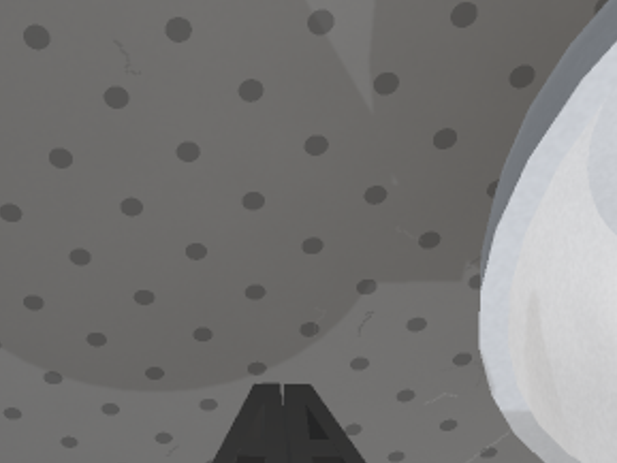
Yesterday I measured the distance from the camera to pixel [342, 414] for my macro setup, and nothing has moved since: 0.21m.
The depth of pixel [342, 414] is 0.21m.
